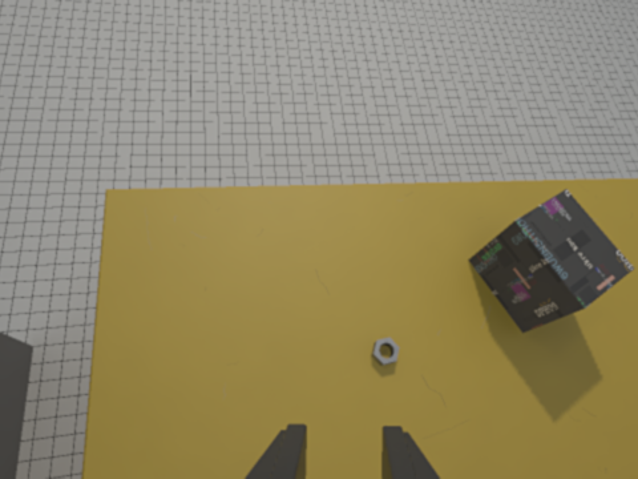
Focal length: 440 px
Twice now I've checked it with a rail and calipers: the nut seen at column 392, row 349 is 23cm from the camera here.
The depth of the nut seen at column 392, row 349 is 23cm.
